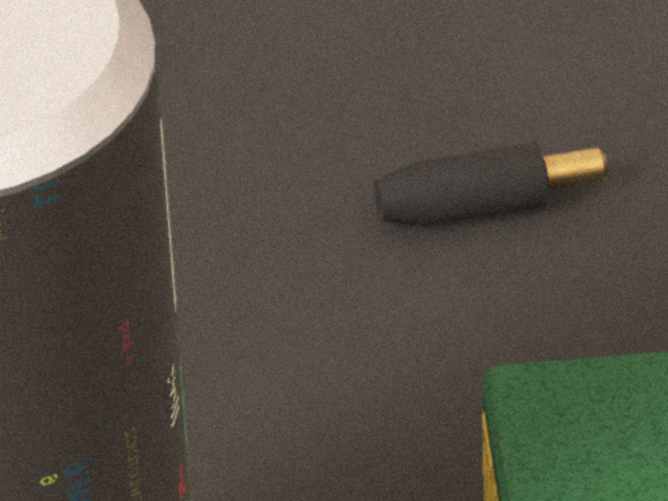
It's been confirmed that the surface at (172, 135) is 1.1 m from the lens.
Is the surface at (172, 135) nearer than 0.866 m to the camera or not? No.
